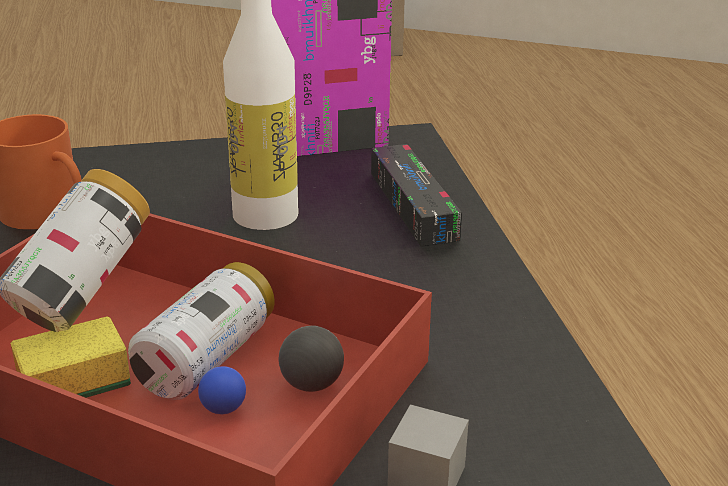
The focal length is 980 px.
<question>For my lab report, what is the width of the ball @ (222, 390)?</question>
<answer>about 39 millimeters</answer>
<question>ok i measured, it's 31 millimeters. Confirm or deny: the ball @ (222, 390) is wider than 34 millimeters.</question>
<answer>no</answer>
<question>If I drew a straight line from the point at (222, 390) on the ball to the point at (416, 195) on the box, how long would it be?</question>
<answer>about 313 millimeters</answer>
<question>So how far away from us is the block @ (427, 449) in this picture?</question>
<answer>about 582 millimeters</answer>
